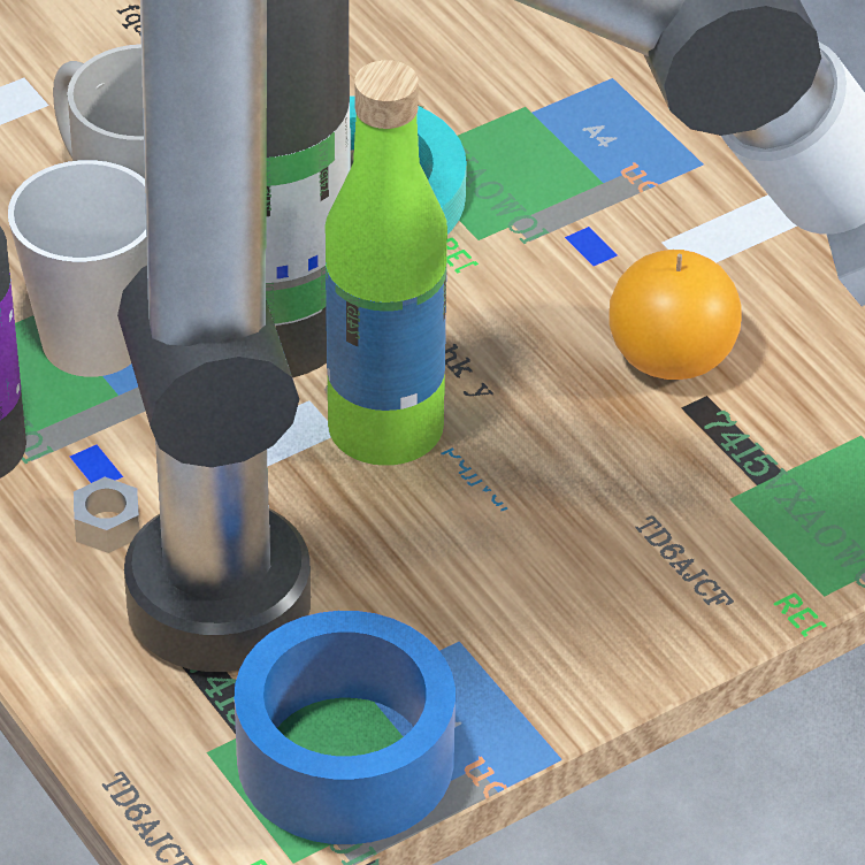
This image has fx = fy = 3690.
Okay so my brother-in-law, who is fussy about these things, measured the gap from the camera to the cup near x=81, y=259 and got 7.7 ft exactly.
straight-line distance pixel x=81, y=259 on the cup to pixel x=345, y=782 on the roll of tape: 1.4 ft.
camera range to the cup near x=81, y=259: 7.7 ft.
